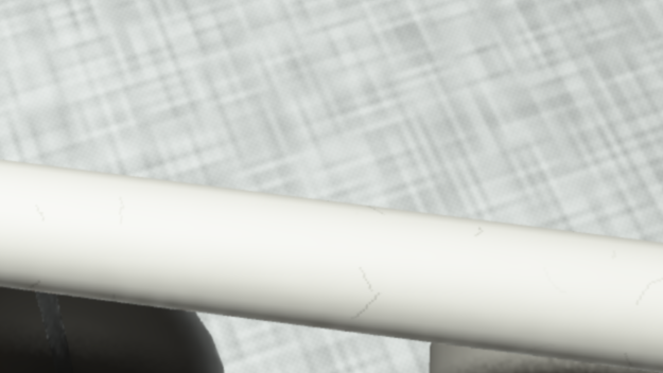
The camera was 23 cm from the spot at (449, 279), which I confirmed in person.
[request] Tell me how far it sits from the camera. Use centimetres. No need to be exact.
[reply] 23 cm
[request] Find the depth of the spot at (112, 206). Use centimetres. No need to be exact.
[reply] 23 cm
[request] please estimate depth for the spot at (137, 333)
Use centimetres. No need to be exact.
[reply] 33 cm
